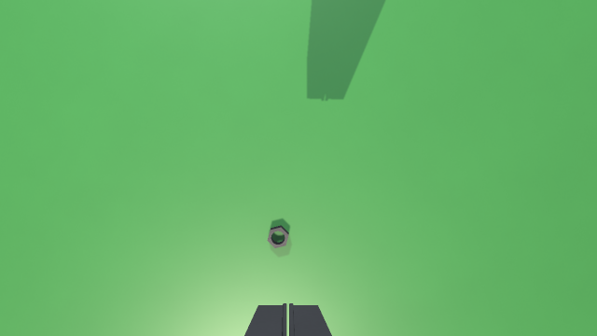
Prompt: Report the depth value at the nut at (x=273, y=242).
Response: about 235 mm

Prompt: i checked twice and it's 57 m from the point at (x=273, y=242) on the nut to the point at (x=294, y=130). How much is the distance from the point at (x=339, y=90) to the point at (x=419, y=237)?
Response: about 85 mm

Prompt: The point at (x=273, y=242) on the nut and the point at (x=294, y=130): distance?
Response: It looks closer to 57 mm, so I'd double-check that 57 m.

